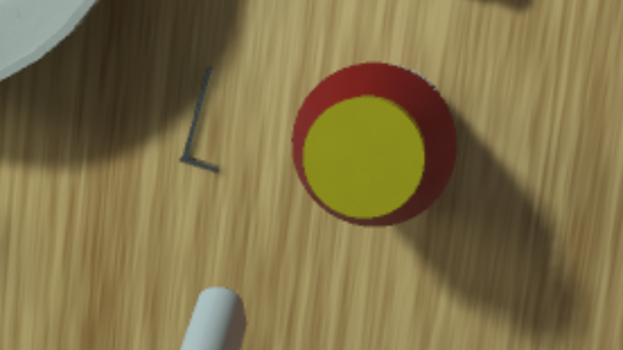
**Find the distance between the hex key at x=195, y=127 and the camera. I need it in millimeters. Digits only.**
276

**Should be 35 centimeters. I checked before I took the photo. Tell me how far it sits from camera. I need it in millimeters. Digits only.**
350

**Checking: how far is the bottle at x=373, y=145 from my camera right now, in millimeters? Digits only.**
213

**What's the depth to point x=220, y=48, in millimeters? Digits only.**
346

